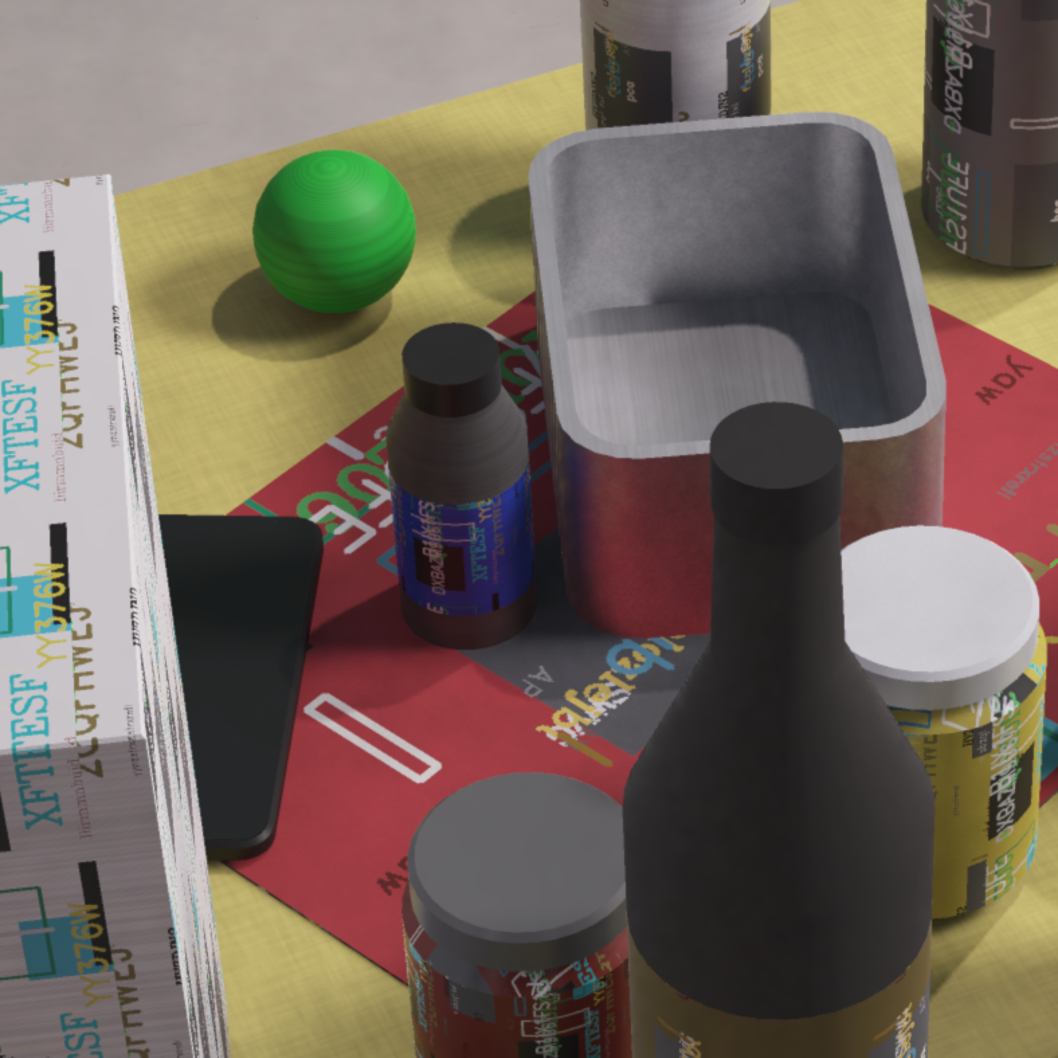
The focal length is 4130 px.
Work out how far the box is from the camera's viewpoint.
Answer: ~0.884 m.
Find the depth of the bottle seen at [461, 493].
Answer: ~1.271 m.
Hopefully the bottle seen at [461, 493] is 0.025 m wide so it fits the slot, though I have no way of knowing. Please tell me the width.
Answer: ~0.043 m.
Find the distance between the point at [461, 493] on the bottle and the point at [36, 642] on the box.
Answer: ~0.397 m.
